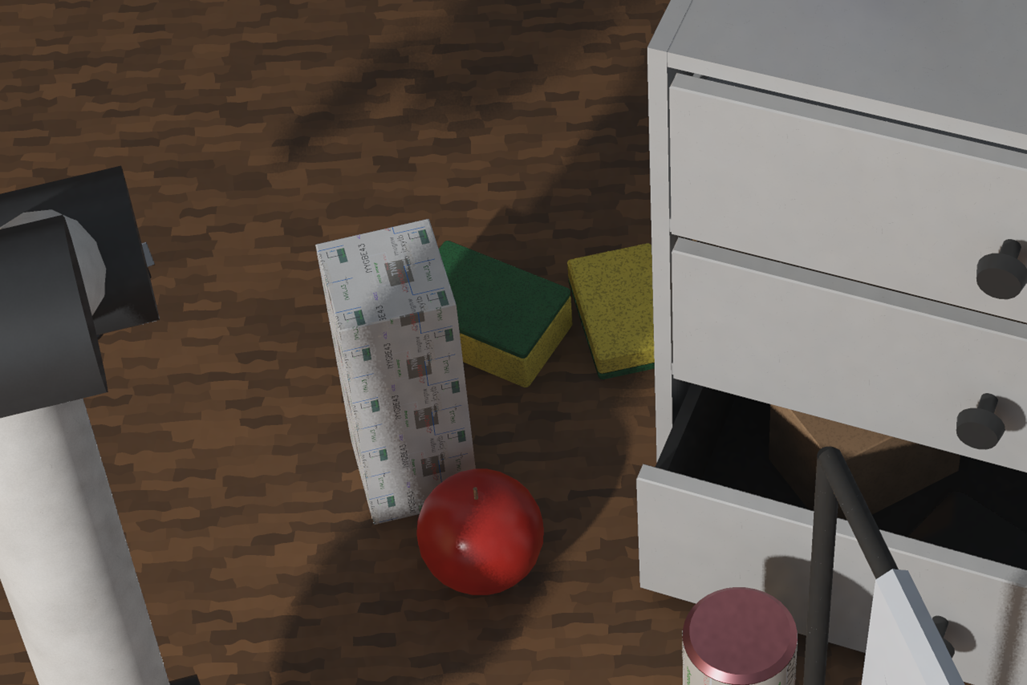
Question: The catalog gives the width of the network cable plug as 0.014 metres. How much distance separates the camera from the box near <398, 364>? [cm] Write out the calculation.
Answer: Actual span ≈ 7.5 cm
Edge pixels: (341, 382), (462, 360)
Apparent span = sqrt((462 - 341)^2 + (382 - 360)^2) = 123 px
Focal length ≈ 2510 px
Distance from the camera = focal length * actual span / apparent span = 2510 * 7.5 / 123 = 153.0 cm
